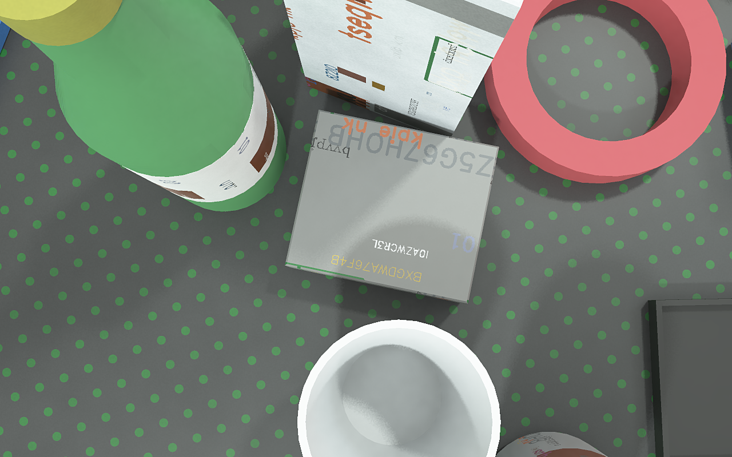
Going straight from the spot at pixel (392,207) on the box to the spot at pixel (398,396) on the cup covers 3.6 inches.
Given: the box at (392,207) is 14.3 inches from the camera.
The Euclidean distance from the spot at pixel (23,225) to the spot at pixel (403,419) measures 8.1 inches.
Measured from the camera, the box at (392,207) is 14.3 inches away.
